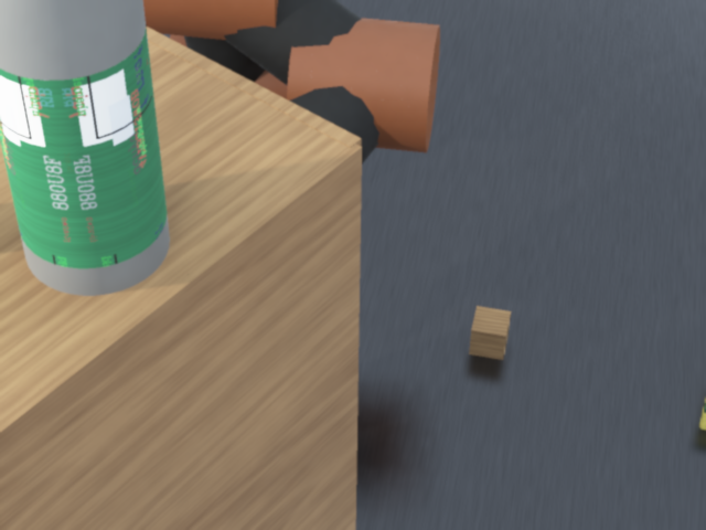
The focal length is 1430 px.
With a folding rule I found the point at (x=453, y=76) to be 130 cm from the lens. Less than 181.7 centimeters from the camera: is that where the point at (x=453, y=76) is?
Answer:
Yes.
